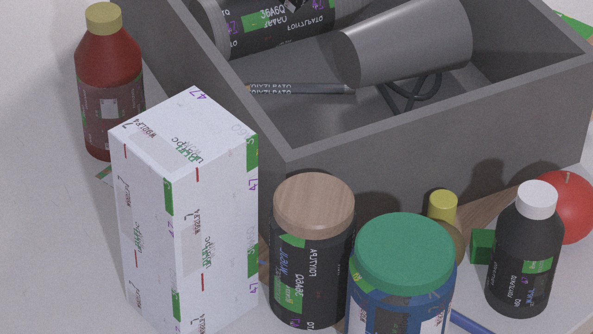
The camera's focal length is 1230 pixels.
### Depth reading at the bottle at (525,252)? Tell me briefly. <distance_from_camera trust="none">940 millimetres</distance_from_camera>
925 millimetres from the camera.

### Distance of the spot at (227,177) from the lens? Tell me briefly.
Roughly 860 millimetres from the viewpoint.

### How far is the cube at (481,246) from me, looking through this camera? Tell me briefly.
Approximately 1005 millimetres.

